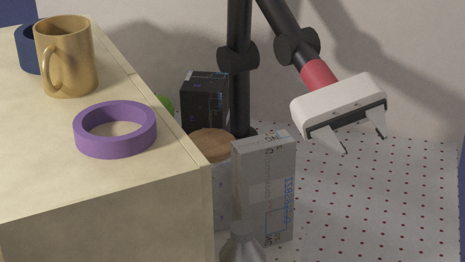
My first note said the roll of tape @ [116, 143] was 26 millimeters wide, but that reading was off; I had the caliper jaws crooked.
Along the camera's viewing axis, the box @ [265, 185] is 967 millimeters out.
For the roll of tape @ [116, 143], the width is 94 millimeters.
